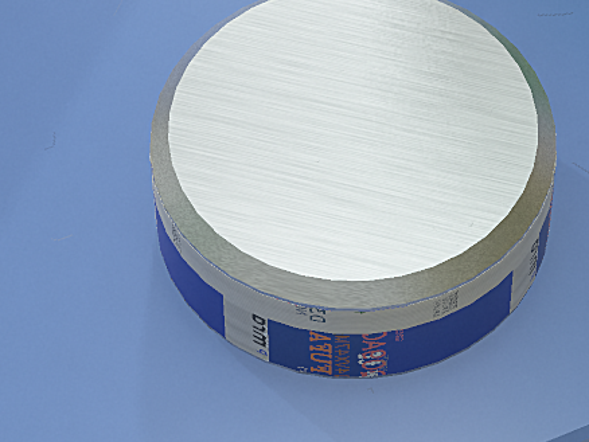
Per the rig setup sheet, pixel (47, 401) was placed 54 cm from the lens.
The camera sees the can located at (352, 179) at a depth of 53 cm.
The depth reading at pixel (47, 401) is 54 cm.
